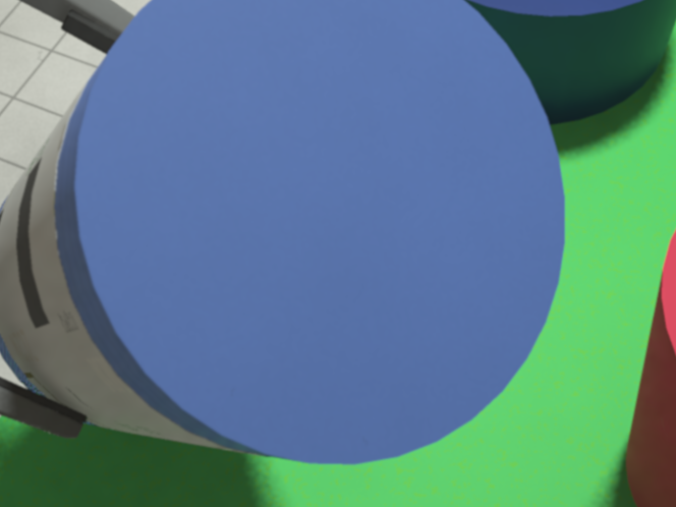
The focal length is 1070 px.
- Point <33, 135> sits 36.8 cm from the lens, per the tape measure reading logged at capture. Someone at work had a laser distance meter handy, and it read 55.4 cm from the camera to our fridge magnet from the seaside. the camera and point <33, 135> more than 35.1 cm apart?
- yes
